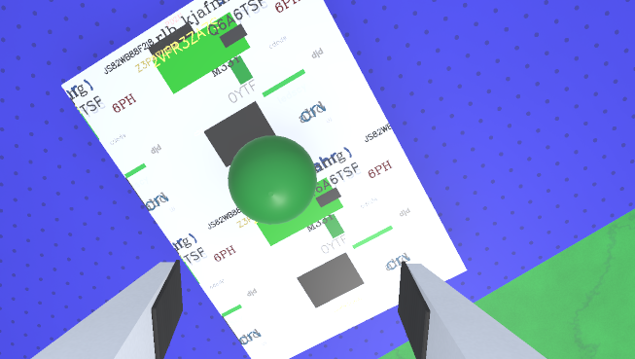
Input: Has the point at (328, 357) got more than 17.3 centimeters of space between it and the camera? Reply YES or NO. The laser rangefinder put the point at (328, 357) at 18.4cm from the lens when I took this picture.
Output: YES
